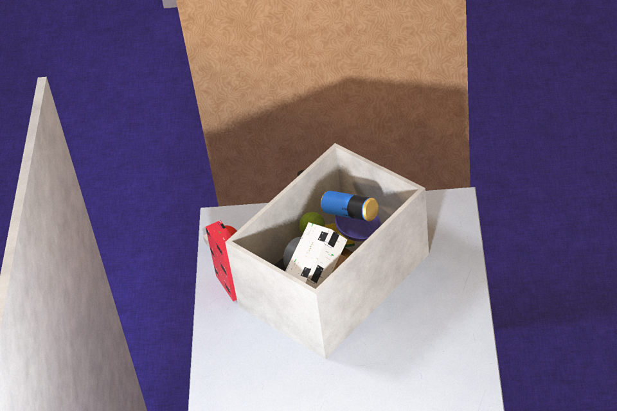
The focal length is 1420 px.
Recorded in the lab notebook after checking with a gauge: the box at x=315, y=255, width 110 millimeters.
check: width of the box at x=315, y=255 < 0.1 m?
no
